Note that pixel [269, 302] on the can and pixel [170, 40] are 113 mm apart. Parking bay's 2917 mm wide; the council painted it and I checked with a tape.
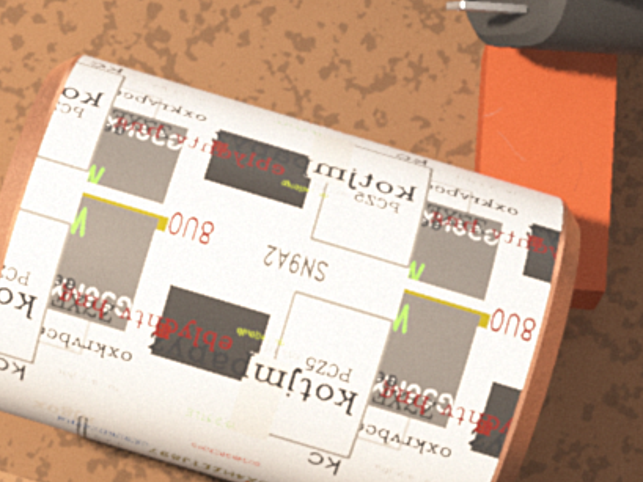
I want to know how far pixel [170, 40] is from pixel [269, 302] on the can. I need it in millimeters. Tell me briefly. I get 113 mm.
